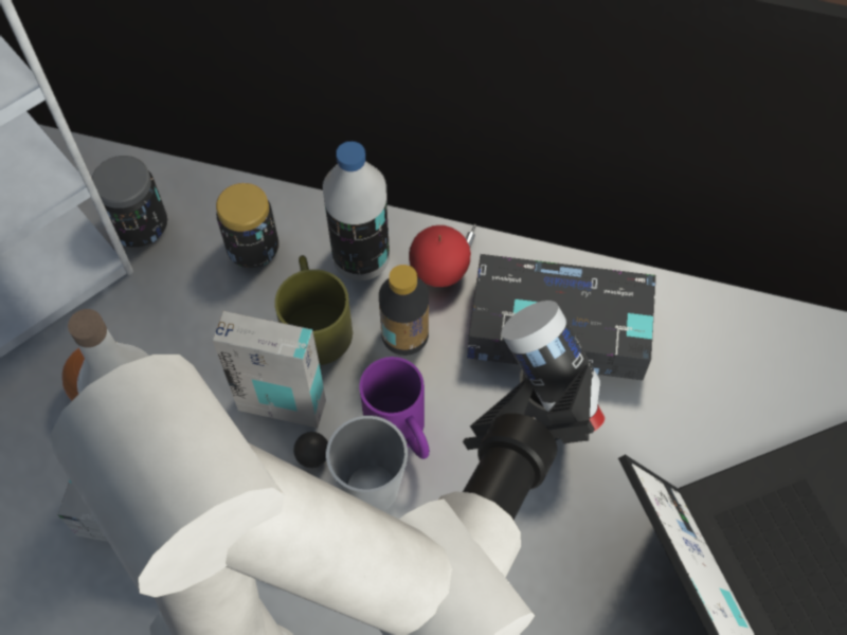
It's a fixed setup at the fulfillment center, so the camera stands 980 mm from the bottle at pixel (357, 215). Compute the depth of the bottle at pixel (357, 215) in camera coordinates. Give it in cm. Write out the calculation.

Distance from the camera = 98.0 cm (from the question)
There's nothing to calculate: the depth is 98.0 cm.
